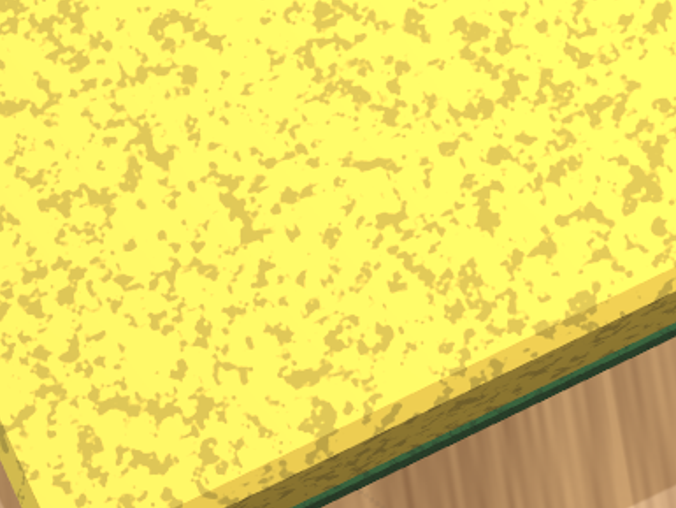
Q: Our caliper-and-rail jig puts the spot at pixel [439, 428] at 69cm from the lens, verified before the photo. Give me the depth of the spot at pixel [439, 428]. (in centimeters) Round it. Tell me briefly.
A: From what you told me, 69cm.
